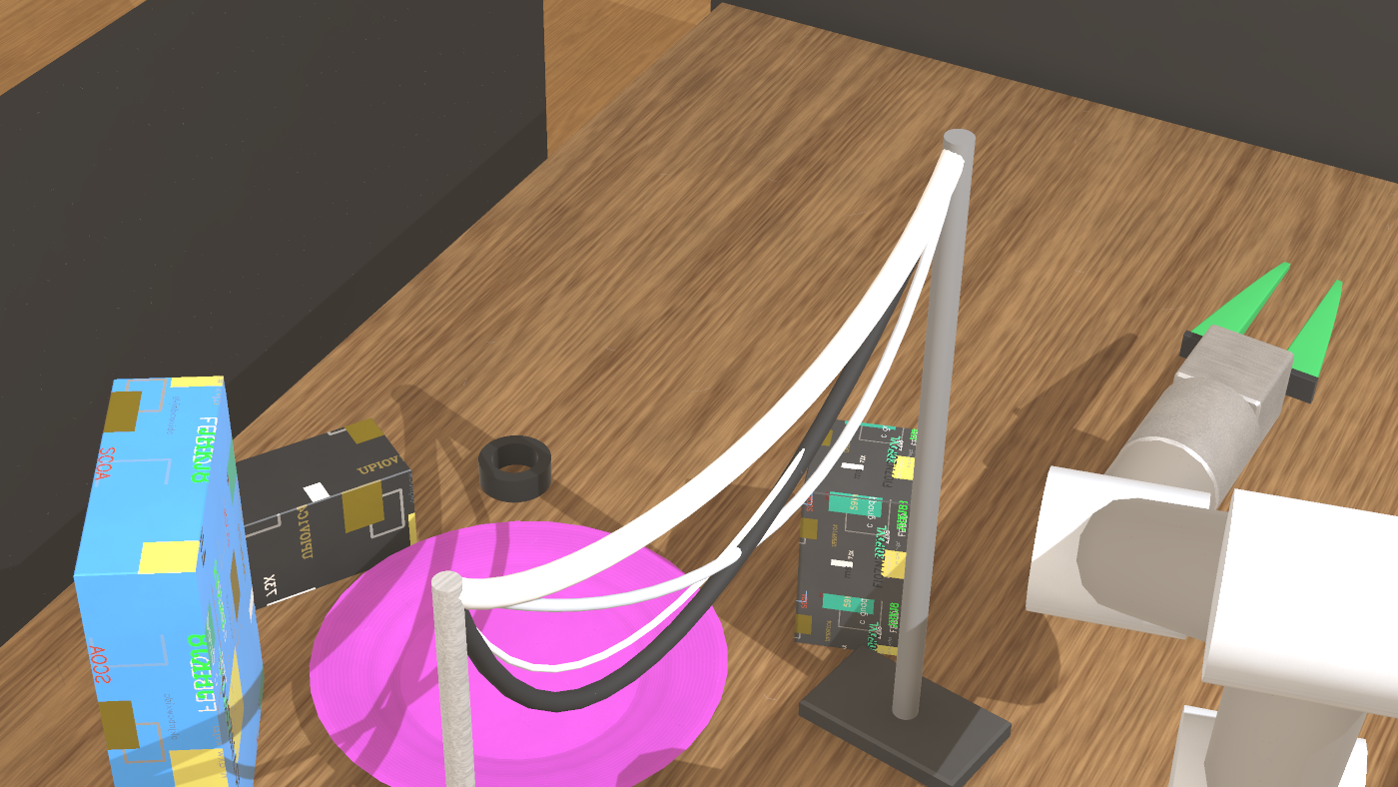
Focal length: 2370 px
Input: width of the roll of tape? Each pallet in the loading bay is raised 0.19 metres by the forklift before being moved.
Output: 0.05 metres
